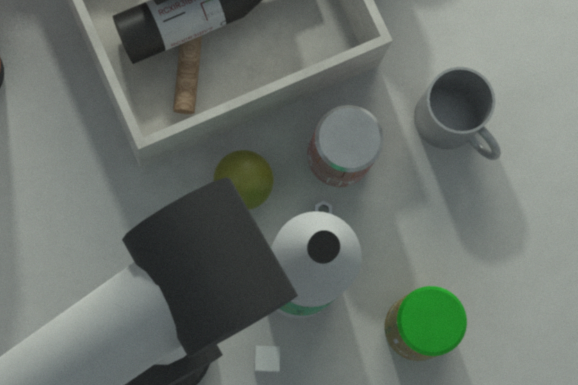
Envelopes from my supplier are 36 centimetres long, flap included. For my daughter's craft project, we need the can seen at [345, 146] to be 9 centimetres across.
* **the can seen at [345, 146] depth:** 171 centimetres
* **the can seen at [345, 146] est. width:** 7 centimetres
